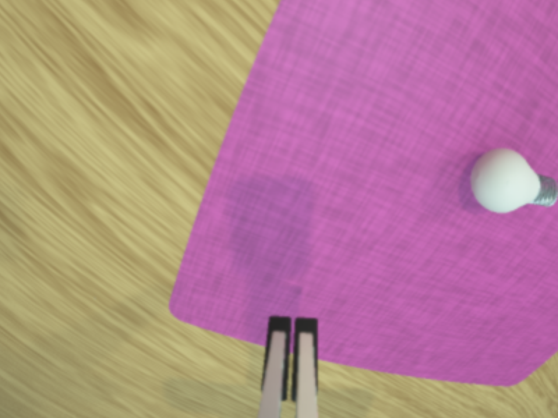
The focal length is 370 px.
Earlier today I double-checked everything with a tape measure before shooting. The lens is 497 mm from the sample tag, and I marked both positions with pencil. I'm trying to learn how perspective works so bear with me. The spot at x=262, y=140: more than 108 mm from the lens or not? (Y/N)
Y.
